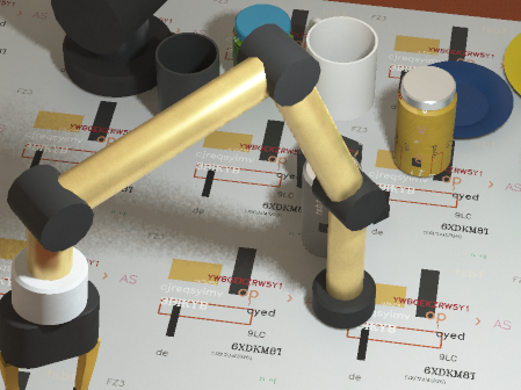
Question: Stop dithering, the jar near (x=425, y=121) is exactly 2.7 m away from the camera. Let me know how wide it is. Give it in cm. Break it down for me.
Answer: Depth ≈ 270.0 cm (from the question)
Edge pixels: (396, 119), (454, 123)
Size in pixels = √((454 − 396)² + (123 − 119)²) = 58 px
Focal length ≈ 1730 px
Physical size = depth × size in pixels ÷ focal length = 270.0 × 58 ÷ 1730 = 9.1 cm
